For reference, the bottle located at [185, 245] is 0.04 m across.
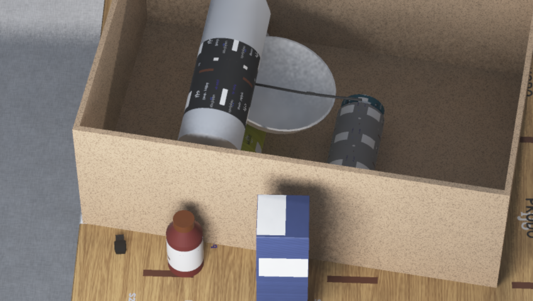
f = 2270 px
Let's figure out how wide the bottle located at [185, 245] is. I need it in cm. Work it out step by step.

Actual size ~ 4.0 cm, as given
Answer: 4.0 cm
